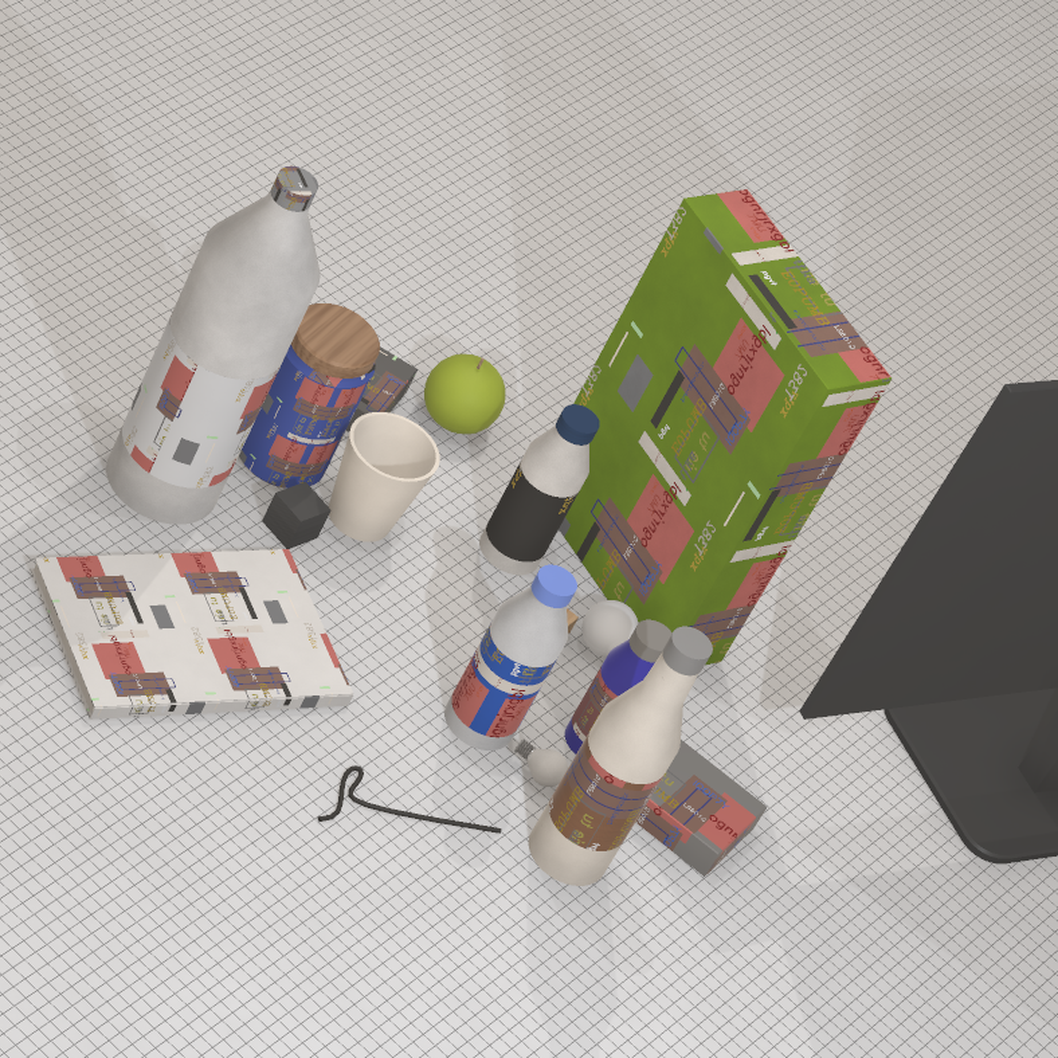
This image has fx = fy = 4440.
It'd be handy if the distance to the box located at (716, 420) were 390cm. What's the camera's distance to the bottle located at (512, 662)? About 318cm from the camera.
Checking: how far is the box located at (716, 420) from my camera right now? 325cm.
